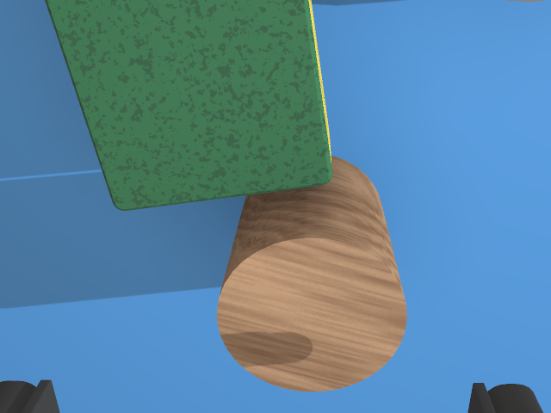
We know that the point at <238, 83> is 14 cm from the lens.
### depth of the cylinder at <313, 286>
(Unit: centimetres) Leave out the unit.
14

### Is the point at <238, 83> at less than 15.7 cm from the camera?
yes

